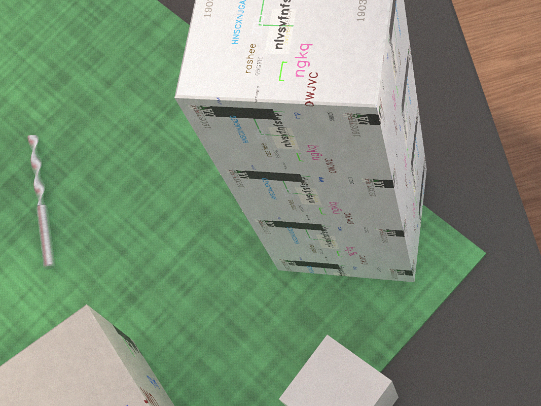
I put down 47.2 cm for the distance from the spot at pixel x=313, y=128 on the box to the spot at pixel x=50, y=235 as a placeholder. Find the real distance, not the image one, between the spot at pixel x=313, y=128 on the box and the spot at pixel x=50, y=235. 24.7 cm.
